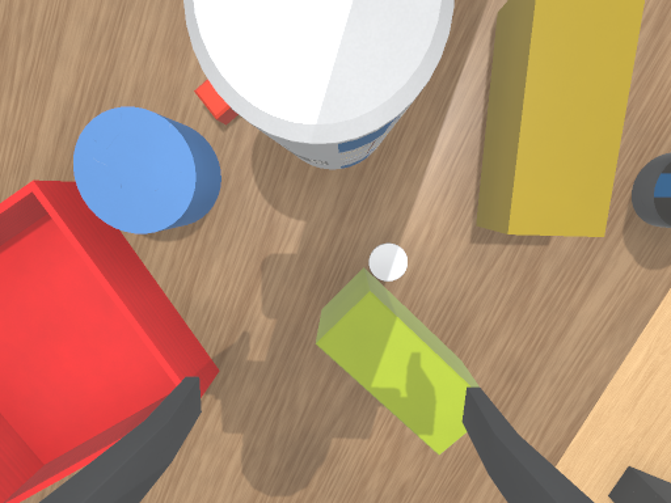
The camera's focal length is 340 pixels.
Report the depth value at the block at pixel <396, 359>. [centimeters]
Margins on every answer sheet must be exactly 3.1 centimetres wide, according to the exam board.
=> about 16.9 centimetres
